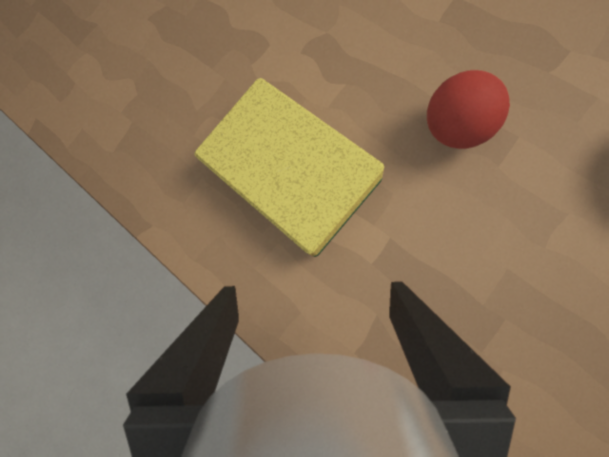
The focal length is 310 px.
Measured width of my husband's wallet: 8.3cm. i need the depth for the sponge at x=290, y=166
about 19.4cm
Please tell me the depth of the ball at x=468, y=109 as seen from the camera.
about 16.3cm
